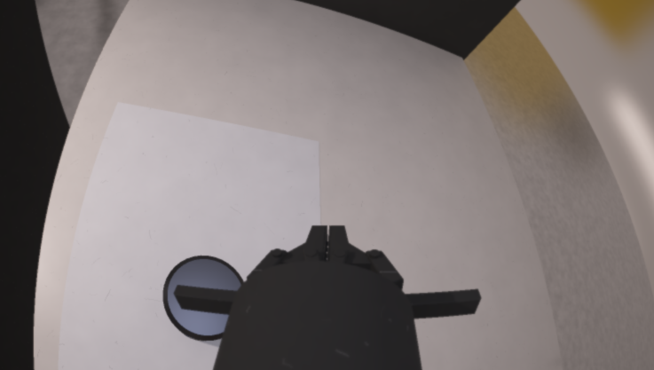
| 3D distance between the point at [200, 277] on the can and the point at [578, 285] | 239.6 cm |
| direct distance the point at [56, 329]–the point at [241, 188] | 28.5 cm |
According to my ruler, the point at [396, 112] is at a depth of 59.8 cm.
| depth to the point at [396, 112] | 59.8 cm |
